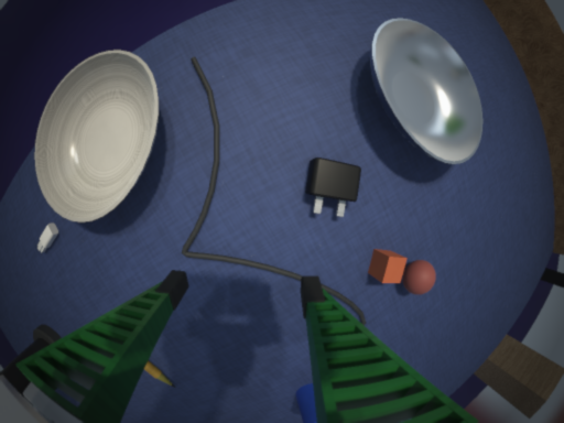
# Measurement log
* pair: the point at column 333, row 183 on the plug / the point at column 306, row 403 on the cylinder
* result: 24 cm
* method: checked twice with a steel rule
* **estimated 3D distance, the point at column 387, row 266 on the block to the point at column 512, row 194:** 33.5 cm
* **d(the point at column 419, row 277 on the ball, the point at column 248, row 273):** 16.3 cm
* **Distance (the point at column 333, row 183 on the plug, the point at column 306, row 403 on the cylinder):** 24 cm
